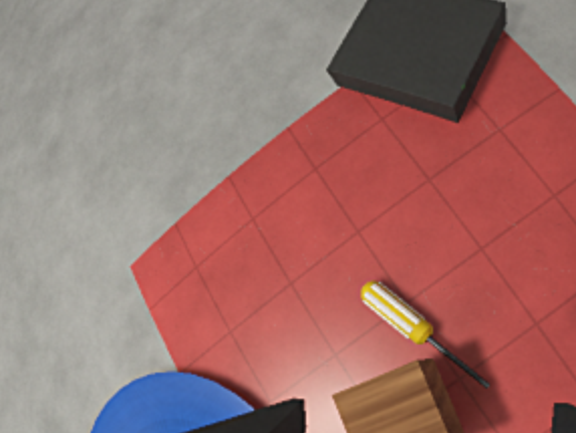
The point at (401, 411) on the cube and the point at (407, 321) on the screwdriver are 2.5 inches apart.
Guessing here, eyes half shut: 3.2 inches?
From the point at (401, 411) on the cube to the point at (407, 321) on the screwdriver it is 2.5 inches.
